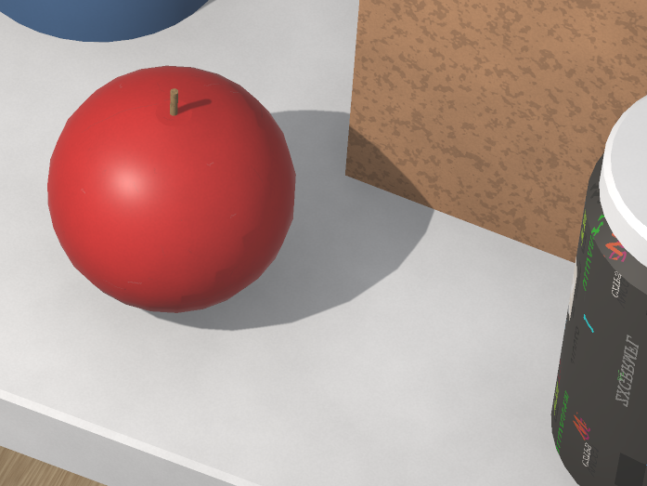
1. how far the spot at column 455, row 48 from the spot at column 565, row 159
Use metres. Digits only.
0.053
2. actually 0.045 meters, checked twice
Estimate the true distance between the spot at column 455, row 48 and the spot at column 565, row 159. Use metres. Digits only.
0.045
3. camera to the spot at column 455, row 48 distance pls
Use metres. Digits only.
1.014
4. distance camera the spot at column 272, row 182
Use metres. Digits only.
1.006
